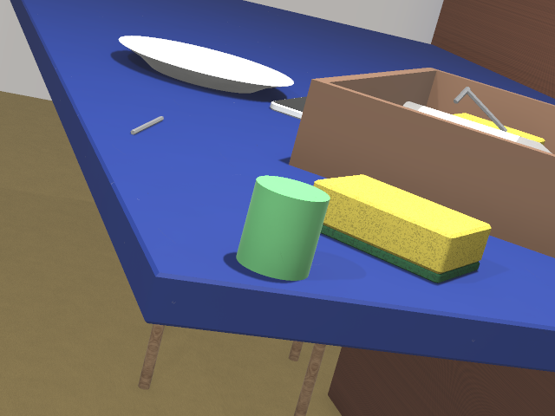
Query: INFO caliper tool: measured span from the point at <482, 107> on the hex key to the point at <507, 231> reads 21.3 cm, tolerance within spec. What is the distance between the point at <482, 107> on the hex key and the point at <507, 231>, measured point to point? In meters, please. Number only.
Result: 0.213
